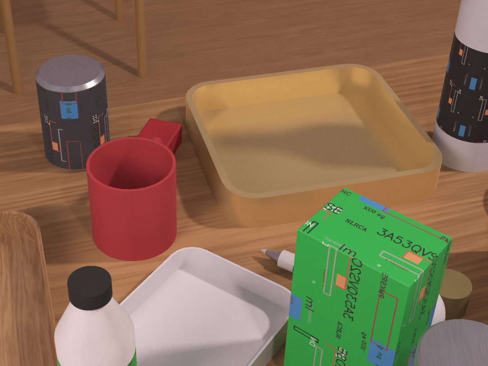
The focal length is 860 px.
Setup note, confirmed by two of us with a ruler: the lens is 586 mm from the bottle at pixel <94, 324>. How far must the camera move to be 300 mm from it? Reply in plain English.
That comes to 286 mm.
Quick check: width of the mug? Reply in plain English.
The mug has a width of 83 mm.
